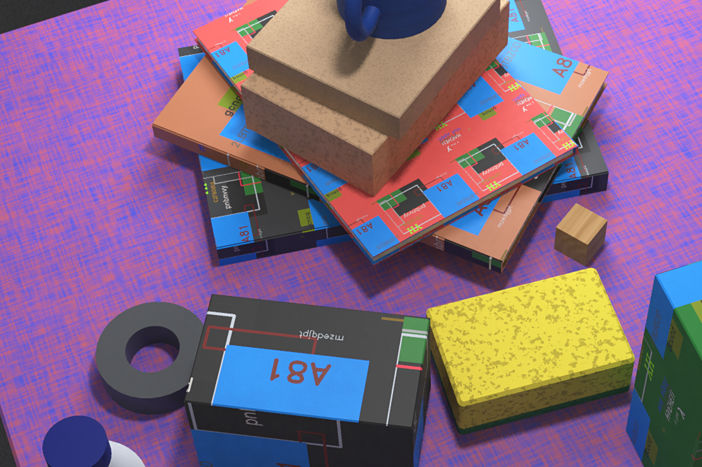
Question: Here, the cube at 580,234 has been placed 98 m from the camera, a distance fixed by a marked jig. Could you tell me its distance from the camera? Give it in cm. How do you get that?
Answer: 98 m can't be right, so I'll go by the picture.
True span ≈ 3.1 cm
Opposite edges: (560, 222), (601, 246)
Span in the image = √((601 − 560)² + (246 − 222)²) = 48 px
Focal length ≈ 1590 px
Distance from the camera = focal length × true span ÷ span in the image = 1590 × 3.1 ÷ 48 = 102.7 cm
